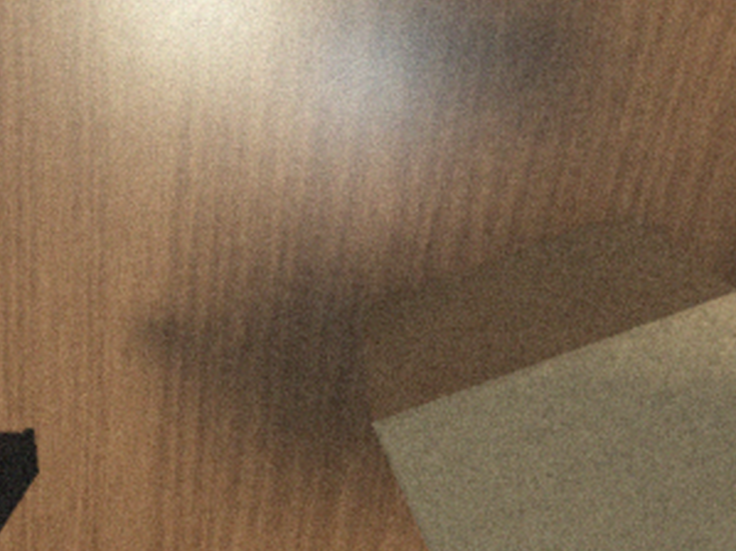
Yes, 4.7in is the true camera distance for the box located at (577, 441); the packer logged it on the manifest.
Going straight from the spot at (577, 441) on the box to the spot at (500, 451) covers 0.5in.
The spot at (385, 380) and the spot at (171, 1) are 3.3in apart.
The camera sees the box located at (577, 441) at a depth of 4.7in.
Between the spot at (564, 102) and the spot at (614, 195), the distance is 0.9in.
